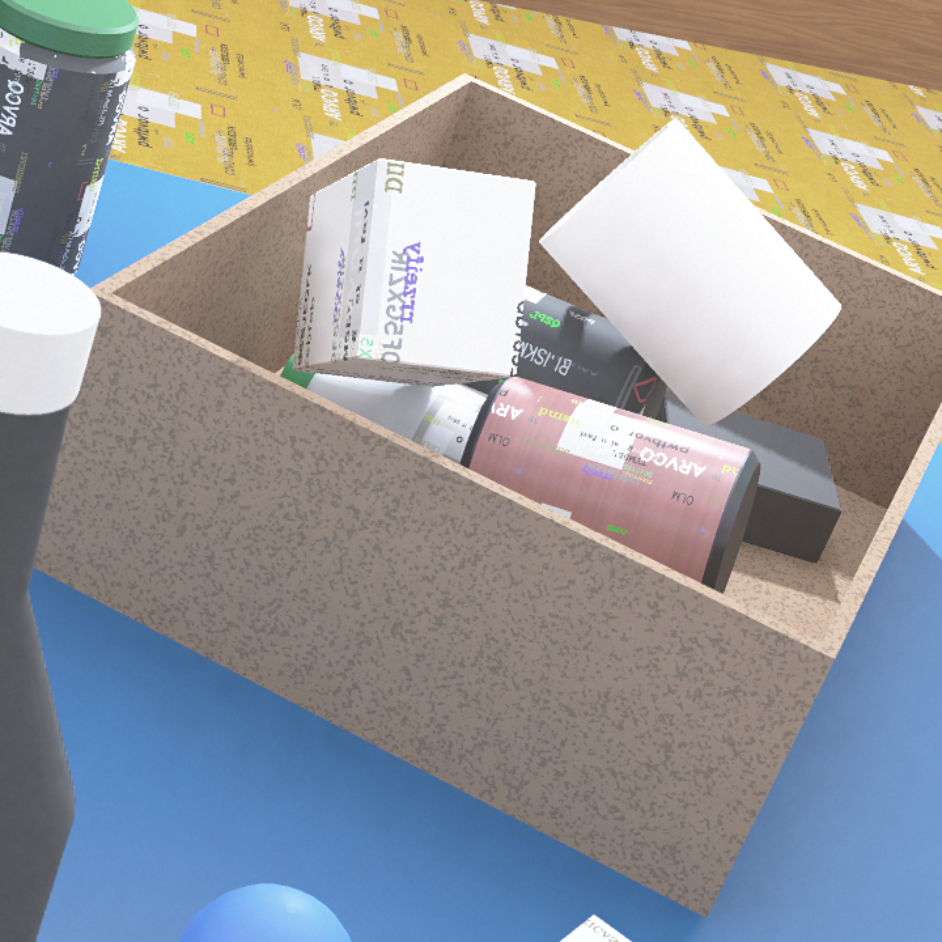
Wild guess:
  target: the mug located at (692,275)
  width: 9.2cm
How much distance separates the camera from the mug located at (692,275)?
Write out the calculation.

Actual size: about 7.8 cm
Opposite edges: (624, 336), (760, 215)
Size in the image = sqrt((760 - 624)^2 + (336 - 215)^2) = 182 px
Focal length: about 2260 px
Distance from the camera = focal length * actual size / size in the image = 2260 * 7.8 / 182 = 96.9 cm
